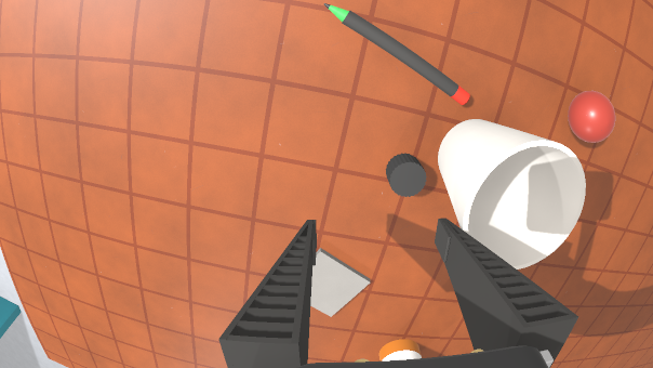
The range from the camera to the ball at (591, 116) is 19.2 cm.
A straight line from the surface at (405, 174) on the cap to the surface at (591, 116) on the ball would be 14.5 cm long.
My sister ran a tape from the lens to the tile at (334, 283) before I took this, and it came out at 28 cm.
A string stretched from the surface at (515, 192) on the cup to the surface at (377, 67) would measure 12.7 cm.
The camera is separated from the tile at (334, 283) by 28 cm.
